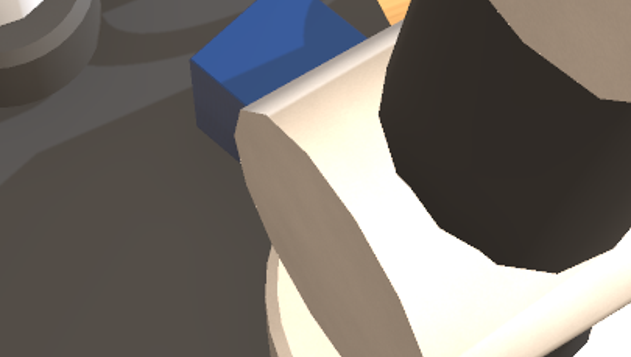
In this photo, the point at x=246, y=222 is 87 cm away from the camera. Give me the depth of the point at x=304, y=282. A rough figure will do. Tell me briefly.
Depth: 75 cm.
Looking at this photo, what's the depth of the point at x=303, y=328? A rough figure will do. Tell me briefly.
80 cm.
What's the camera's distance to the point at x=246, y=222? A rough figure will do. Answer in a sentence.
The depth is 87 cm.
